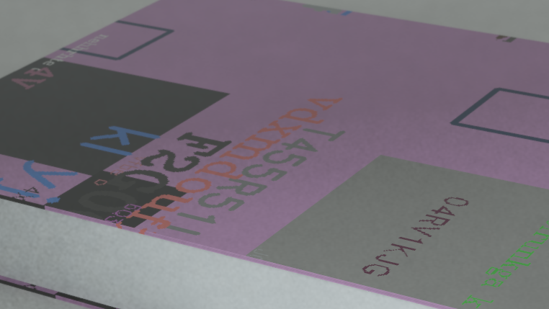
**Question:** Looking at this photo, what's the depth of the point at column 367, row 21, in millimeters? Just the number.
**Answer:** 454

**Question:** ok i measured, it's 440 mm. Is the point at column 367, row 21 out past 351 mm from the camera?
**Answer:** yes

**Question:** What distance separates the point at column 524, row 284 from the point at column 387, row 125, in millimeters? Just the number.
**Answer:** 80

